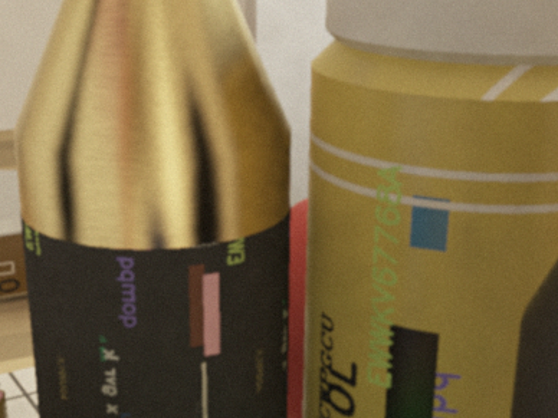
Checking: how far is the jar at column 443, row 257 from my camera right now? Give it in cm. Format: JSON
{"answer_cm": 16.9}
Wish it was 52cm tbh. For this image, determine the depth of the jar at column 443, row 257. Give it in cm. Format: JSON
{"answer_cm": 16.9}
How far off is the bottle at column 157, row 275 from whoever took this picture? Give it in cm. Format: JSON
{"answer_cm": 17.5}
